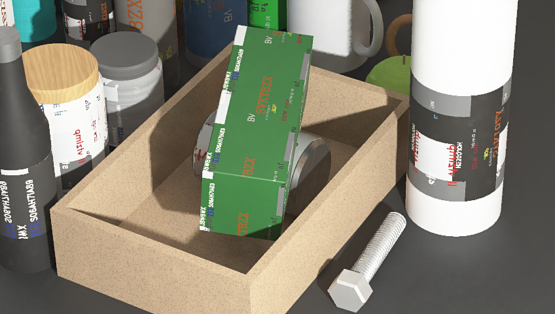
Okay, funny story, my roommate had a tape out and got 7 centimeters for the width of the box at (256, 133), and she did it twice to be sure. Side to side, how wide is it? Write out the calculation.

True span = 7.0 cm (as stated)
There's nothing to calculate: the width is 7.0 cm.
